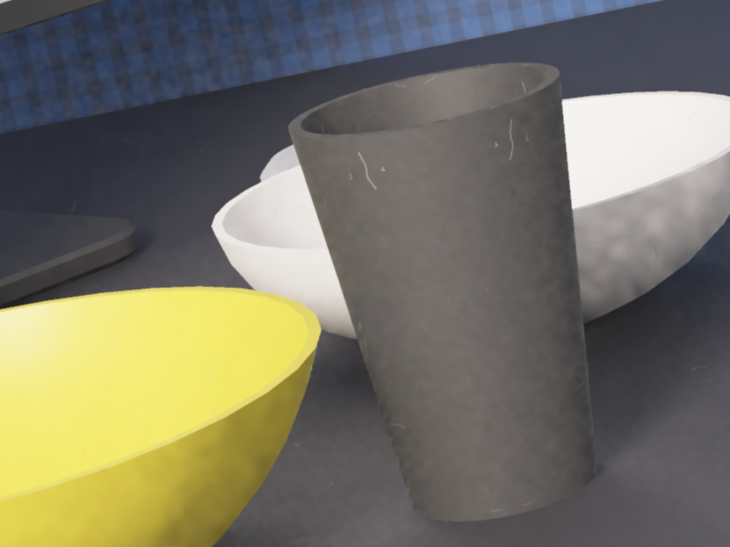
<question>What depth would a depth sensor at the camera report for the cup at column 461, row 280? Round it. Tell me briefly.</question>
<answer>The range from the camera to the cup at column 461, row 280 is 28 in.</answer>
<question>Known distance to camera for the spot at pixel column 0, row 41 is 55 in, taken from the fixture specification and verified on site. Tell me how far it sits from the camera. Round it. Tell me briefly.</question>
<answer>The range from the camera to the spot at pixel column 0, row 41 is 55 in.</answer>
